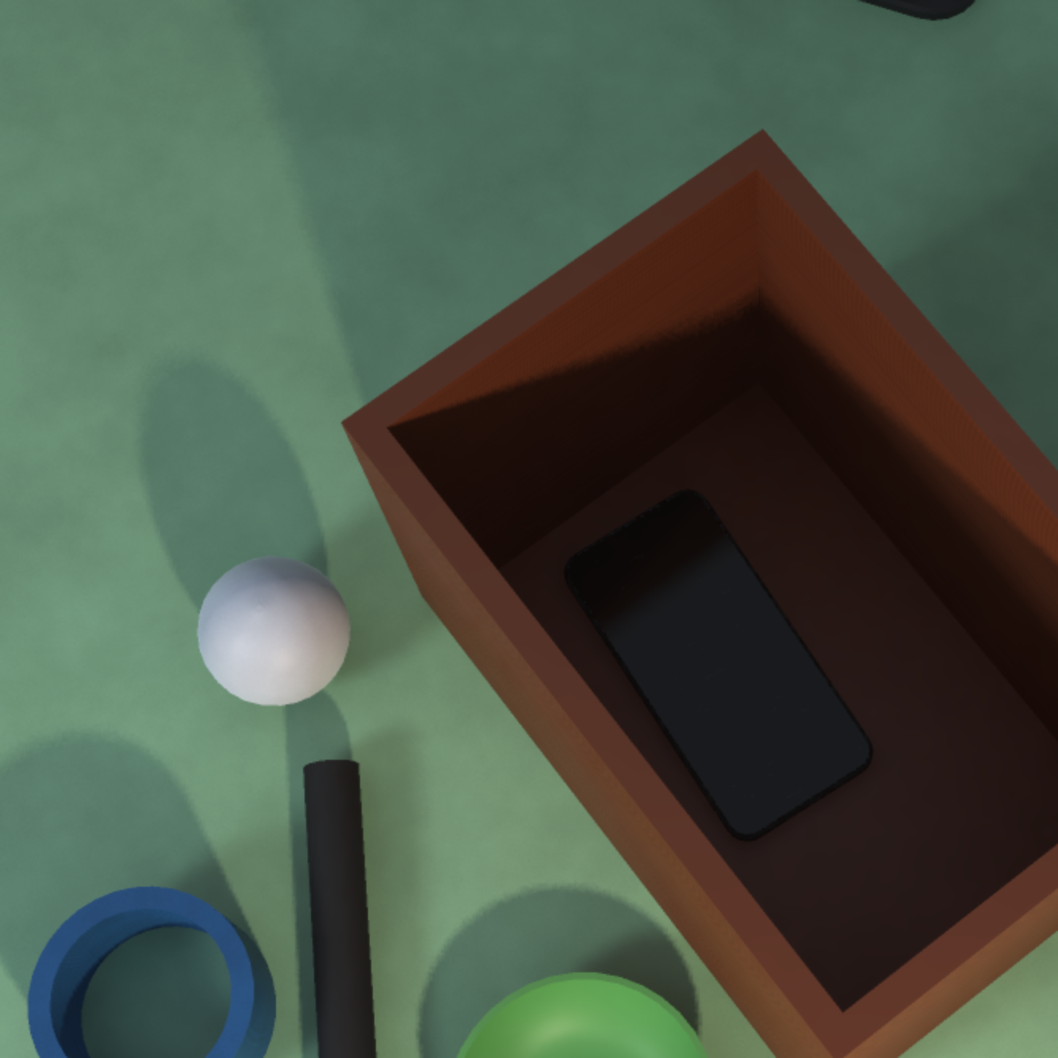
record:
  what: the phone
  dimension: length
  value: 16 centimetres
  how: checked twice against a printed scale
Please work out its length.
It's 16 centimetres long.

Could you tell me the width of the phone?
7.6 centimetres wide.

